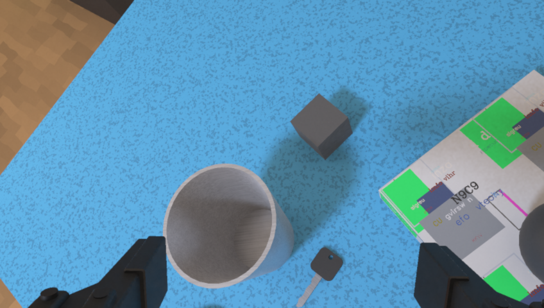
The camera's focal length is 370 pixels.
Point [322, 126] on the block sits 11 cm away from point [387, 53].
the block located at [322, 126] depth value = 32 cm
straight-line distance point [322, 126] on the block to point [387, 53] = 11 cm
